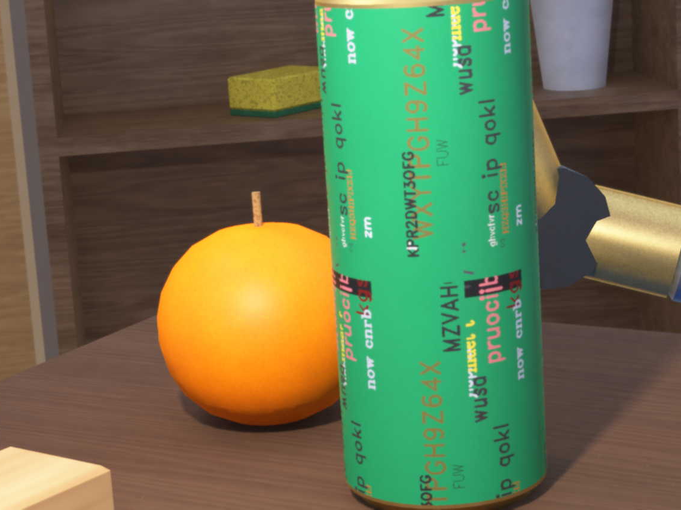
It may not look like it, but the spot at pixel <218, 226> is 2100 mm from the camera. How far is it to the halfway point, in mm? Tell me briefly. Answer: It works out to 1050 mm.
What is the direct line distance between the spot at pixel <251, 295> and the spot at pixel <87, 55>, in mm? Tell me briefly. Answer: Straight line: 1491 mm.
